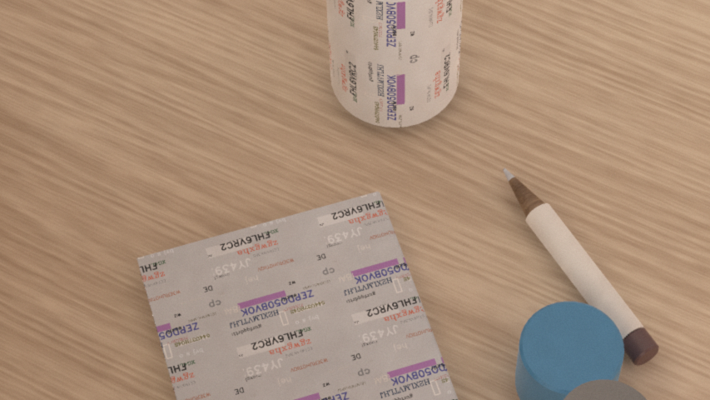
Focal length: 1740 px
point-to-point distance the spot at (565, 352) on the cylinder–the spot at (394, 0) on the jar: 19 cm
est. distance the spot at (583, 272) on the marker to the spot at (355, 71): 15.8 cm
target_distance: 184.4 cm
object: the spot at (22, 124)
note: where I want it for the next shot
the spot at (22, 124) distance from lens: 95.9 cm
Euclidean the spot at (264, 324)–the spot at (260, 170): 10.1 cm
